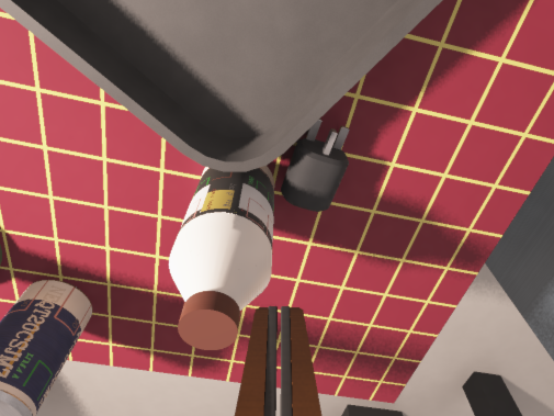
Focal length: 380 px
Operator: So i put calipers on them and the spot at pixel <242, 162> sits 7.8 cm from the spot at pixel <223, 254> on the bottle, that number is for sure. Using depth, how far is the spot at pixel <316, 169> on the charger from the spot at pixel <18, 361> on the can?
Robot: 27.9 cm.
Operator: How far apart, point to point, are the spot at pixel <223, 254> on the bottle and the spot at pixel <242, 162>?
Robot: 7.8 cm.
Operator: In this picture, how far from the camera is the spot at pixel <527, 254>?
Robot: 73.9 cm.
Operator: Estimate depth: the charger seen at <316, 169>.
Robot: 27.8 cm.
